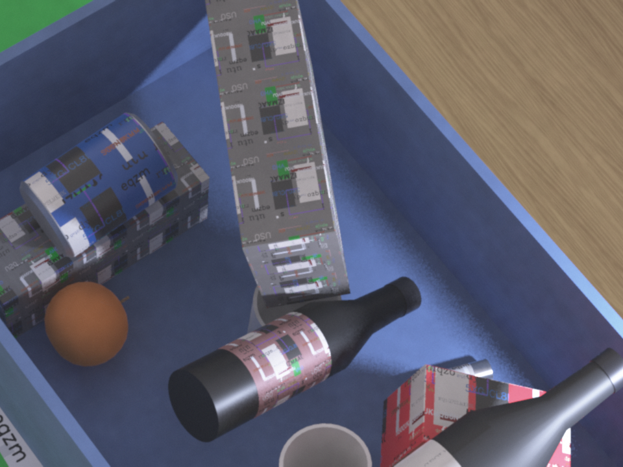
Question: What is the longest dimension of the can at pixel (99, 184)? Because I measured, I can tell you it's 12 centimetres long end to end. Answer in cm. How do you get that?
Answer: Physical span ≈ 12.0 cm (given)
There's nothing to calculate: the length is 12.0 cm.
